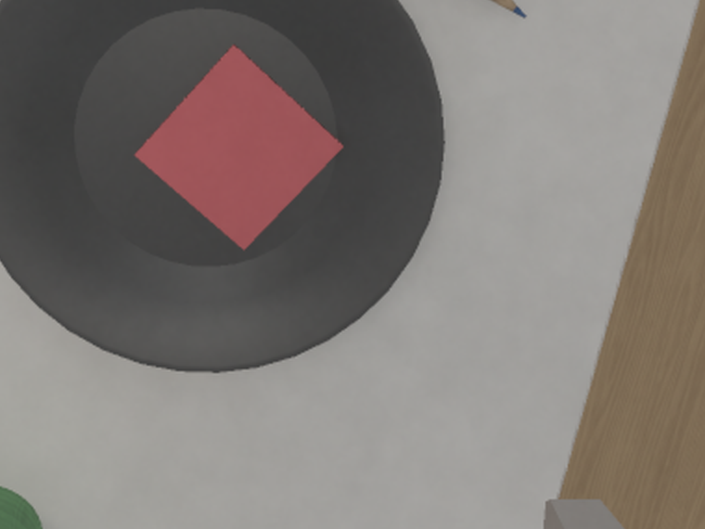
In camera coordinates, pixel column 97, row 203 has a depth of 41.2 cm.
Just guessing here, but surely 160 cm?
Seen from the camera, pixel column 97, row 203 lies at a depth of 41.2 cm.
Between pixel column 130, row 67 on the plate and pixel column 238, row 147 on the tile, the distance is 5.2 cm.
